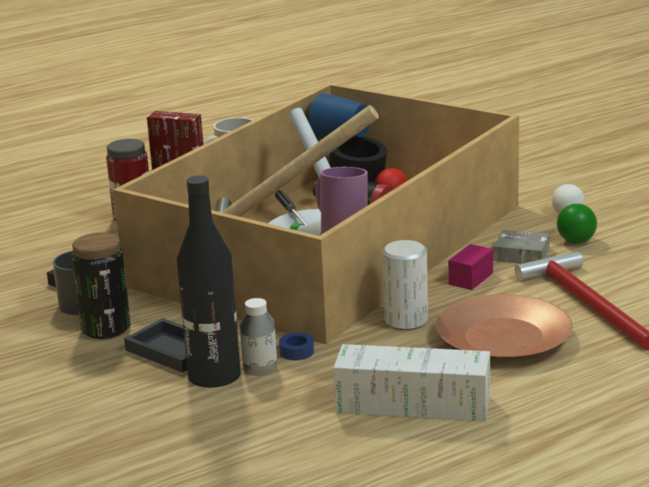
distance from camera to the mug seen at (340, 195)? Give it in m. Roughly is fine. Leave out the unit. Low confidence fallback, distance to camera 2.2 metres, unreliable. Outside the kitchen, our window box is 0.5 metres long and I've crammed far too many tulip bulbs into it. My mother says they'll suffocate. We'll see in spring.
2.3
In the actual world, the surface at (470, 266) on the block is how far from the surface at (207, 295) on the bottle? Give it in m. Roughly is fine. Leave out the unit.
0.5
